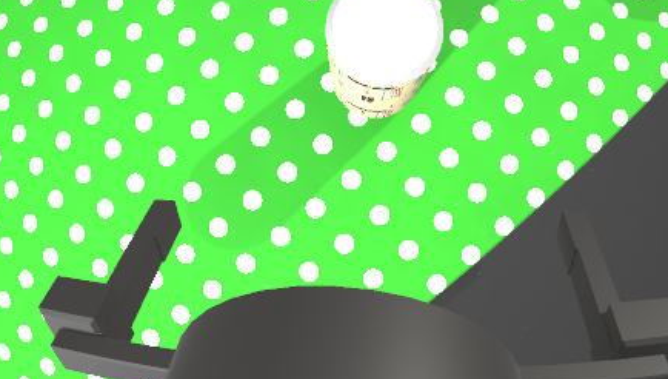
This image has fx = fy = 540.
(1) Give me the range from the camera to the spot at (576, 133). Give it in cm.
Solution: ~39.9 centimetres.
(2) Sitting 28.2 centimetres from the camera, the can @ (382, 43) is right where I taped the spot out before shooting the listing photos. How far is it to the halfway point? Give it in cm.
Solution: 14.1 centimetres.
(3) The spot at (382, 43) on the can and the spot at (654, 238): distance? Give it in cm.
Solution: ~105.6 centimetres.
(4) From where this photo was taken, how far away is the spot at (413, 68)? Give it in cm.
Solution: ~28.1 centimetres.
